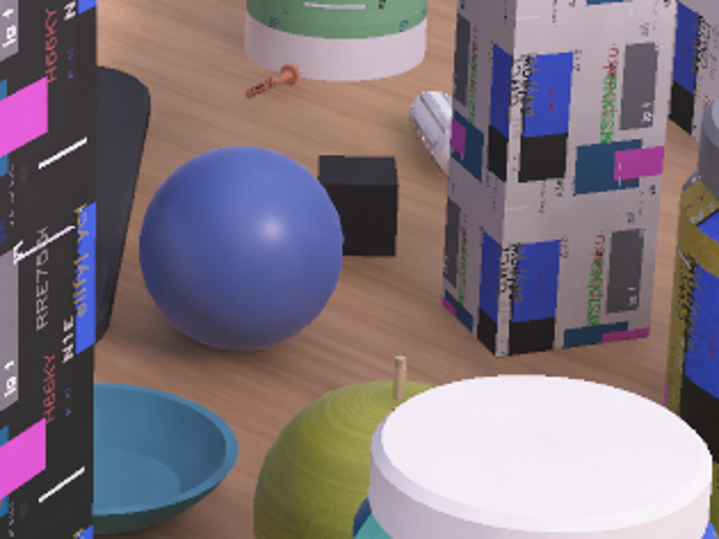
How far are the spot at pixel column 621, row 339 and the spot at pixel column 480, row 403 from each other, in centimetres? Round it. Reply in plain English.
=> Straight-line distance, the spot at pixel column 621, row 339 to the spot at pixel column 480, row 403: 29 cm.
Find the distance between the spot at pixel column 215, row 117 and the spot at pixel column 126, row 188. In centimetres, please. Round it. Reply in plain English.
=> Straight-line distance, the spot at pixel column 215, row 117 to the spot at pixel column 126, row 188: 9 cm.
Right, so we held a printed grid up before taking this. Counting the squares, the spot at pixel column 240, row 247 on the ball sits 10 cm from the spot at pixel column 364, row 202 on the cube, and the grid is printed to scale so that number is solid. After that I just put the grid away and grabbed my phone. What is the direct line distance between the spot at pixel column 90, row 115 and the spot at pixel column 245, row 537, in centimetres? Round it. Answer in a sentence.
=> A straight line from the spot at pixel column 90, row 115 to the spot at pixel column 245, row 537 would be 23 cm long.
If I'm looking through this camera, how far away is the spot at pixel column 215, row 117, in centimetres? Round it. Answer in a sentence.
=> The distance between the lens and the spot at pixel column 215, row 117 is 114 cm.
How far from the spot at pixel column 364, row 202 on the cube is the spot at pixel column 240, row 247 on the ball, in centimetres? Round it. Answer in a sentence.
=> A straight line from the spot at pixel column 240, row 247 on the ball to the spot at pixel column 364, row 202 on the cube would be 10 cm long.
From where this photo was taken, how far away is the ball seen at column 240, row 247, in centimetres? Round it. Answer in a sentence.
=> The depth at the ball seen at column 240, row 247 is 93 cm.
